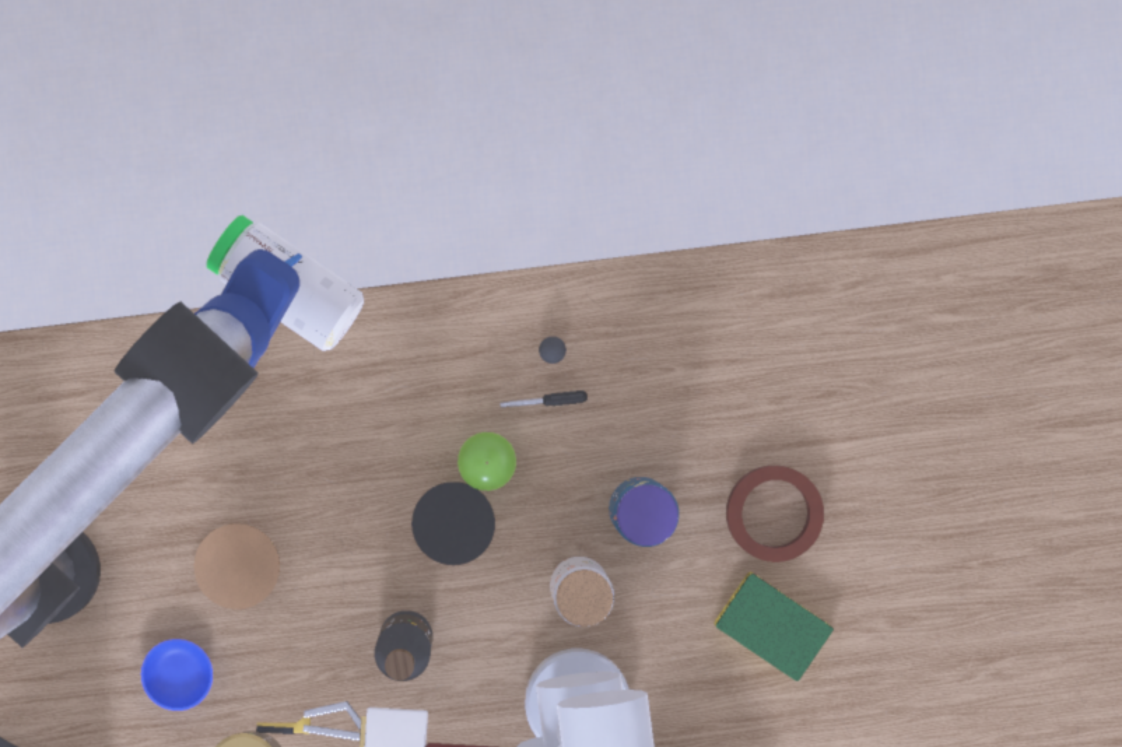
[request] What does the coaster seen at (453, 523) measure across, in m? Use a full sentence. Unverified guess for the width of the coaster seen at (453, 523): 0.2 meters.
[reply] For the coaster seen at (453, 523), the width is 0.09 meters.
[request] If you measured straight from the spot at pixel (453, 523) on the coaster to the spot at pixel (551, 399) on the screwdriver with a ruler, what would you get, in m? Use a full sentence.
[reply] The 3D distance between the spot at pixel (453, 523) on the coaster and the spot at pixel (551, 399) on the screwdriver comes to 0.18 meters.
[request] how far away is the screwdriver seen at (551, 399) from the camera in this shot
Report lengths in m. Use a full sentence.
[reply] The depth of the screwdriver seen at (551, 399) is 2.51 meters.
